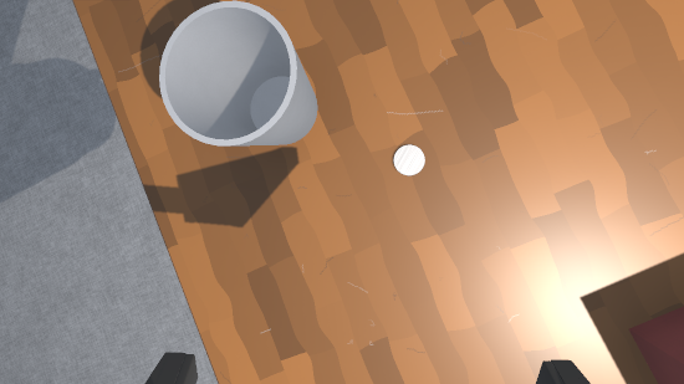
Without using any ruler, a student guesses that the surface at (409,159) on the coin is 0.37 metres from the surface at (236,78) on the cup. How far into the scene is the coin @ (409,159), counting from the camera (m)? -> 0.278 metres or so.
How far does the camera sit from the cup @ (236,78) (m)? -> 0.267 metres or so.
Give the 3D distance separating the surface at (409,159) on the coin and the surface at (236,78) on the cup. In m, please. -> About 0.115 metres apart.
